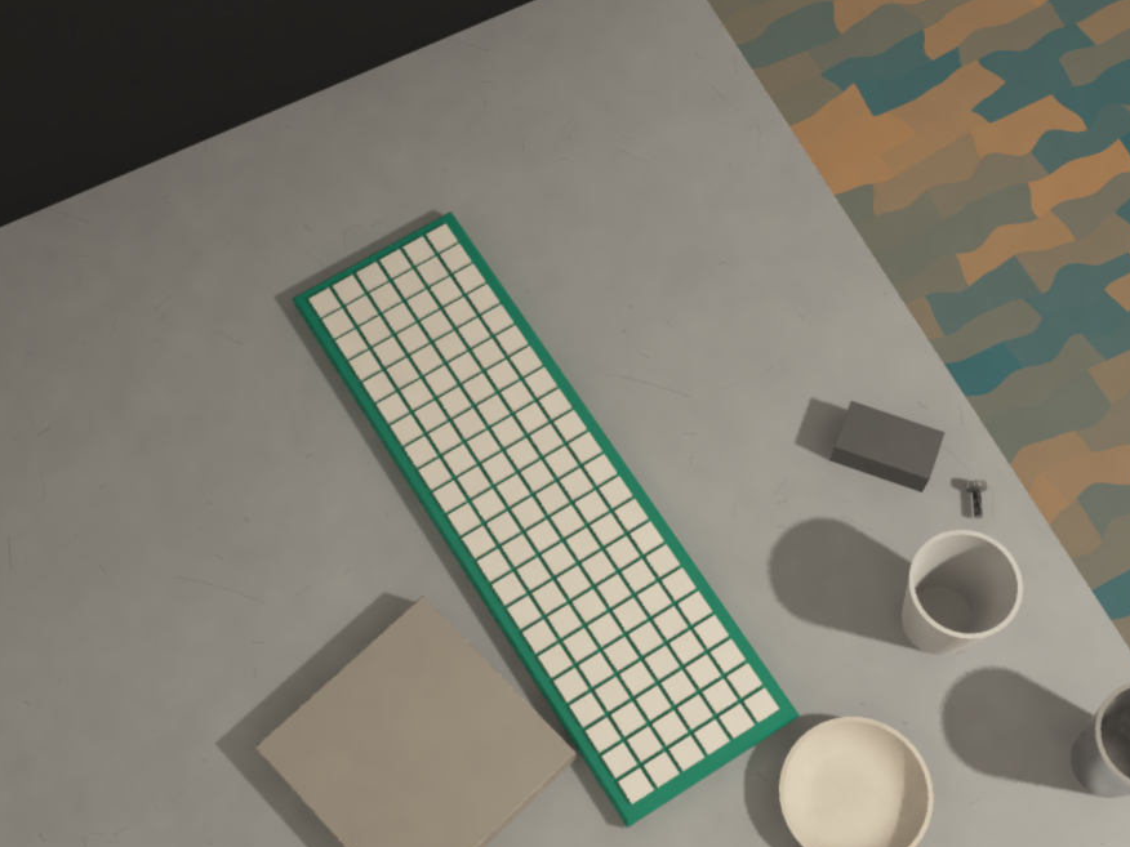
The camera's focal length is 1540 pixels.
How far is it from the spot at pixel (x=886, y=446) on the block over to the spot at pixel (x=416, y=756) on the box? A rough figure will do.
37 cm

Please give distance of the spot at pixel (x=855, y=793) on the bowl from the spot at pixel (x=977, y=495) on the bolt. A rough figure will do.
22 cm

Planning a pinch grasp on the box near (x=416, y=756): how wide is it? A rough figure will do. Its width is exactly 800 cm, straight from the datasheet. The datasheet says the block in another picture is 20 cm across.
Roughly 14 cm. The 800 cm figure must have the wrong number or unit.

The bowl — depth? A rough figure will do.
97 cm

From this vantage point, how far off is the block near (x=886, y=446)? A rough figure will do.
103 cm

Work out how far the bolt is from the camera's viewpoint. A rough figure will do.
104 cm

